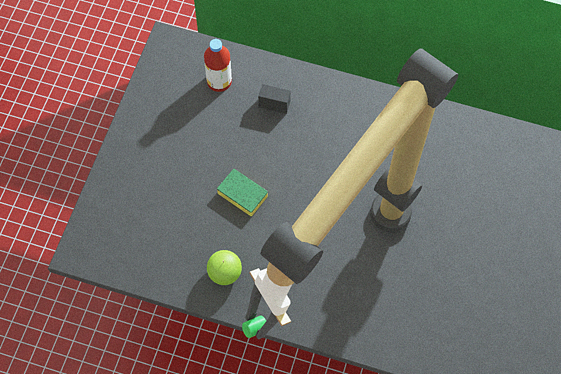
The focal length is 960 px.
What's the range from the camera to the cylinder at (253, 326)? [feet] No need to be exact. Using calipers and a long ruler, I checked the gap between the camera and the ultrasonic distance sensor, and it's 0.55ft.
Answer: Roughly 6ft
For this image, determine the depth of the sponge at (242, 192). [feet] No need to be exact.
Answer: Roughly 8ft
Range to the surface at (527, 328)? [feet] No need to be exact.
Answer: Roughly 8ft
